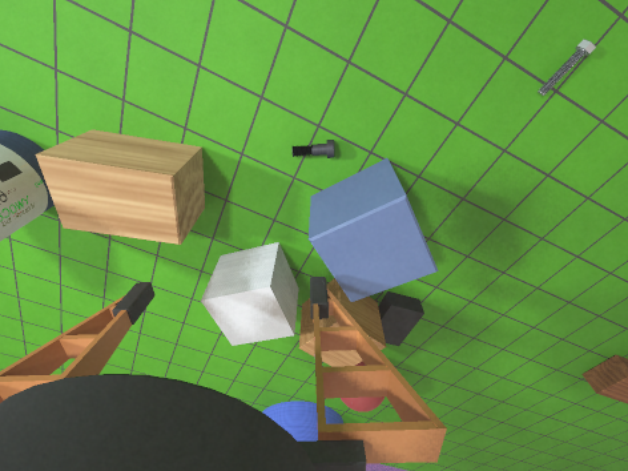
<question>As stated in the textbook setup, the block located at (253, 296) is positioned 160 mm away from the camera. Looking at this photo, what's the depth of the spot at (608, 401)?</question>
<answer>approximately 281 mm</answer>
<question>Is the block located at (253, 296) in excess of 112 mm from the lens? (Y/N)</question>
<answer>Y</answer>
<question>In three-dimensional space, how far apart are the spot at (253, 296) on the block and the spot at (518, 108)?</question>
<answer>approximately 157 mm</answer>
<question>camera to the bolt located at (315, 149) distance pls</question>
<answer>approximately 151 mm</answer>
